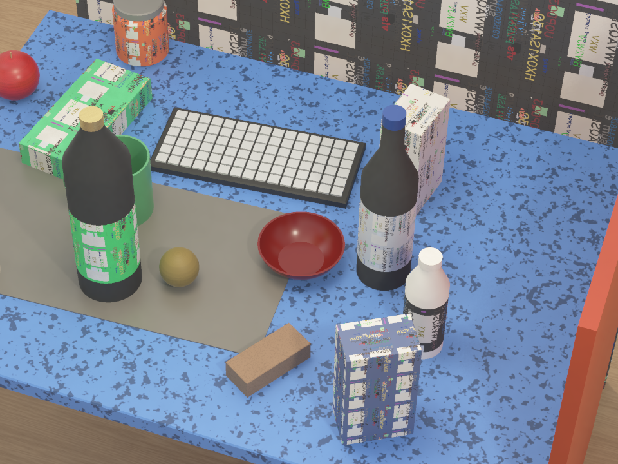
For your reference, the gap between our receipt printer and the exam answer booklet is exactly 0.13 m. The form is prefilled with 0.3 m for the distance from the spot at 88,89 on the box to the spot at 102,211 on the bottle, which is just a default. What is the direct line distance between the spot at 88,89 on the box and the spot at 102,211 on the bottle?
0.41 m
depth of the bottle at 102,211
2.07 m
